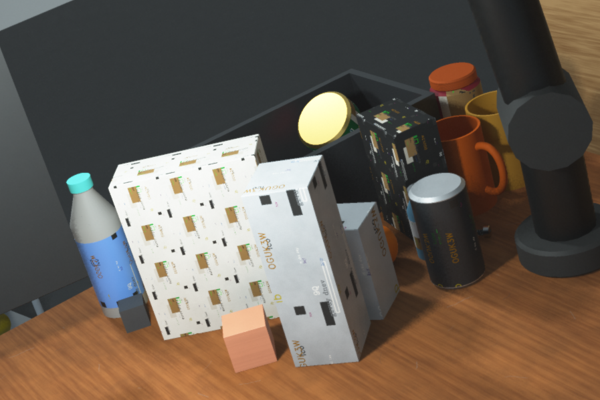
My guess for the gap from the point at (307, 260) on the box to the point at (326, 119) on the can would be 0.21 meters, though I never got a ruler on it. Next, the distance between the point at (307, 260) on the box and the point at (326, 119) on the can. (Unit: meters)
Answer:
0.4 meters
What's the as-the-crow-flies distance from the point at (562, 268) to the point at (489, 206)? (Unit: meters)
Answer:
0.21 meters
